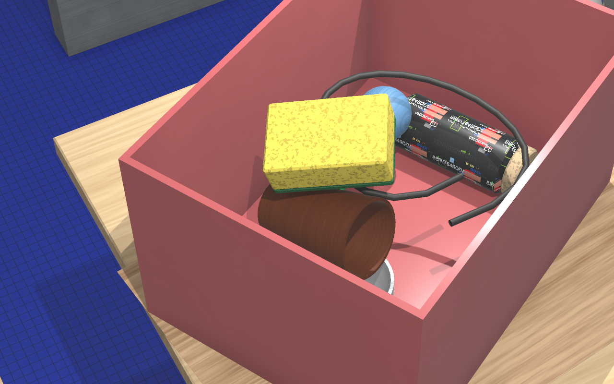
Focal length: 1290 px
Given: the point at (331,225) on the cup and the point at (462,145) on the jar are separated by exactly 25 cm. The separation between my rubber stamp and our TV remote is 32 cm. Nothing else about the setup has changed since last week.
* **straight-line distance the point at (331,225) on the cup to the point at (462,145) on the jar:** 25 cm
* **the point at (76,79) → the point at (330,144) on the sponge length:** 161.8 cm
